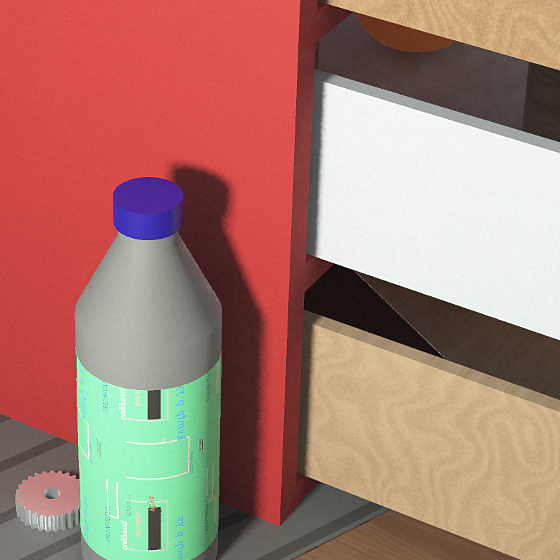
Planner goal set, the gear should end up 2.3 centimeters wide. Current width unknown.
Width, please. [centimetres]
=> Around 3 centimeters across.
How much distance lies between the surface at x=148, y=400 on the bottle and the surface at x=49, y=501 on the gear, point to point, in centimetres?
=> 12.6 centimeters or so.
